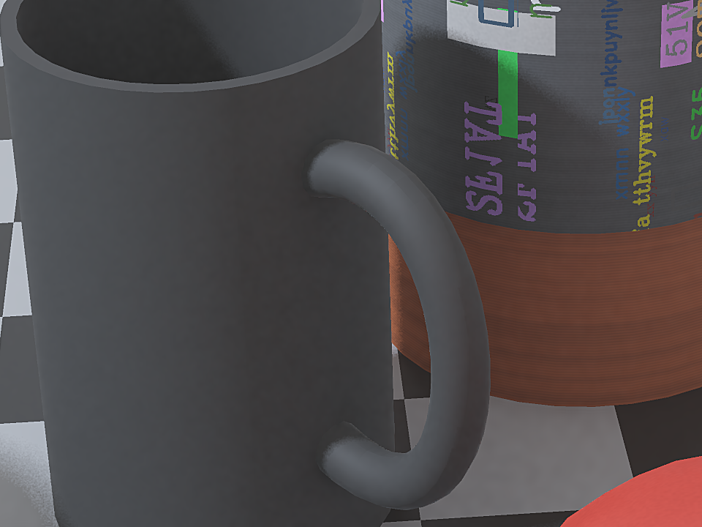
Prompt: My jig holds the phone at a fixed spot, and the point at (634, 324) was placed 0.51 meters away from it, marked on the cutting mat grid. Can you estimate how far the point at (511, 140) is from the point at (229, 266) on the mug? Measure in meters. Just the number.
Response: 0.079

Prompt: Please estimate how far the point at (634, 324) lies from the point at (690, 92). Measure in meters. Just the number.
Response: 0.051

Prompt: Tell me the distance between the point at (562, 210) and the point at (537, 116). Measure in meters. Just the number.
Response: 0.021

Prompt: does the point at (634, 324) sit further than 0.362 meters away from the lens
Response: Yes.

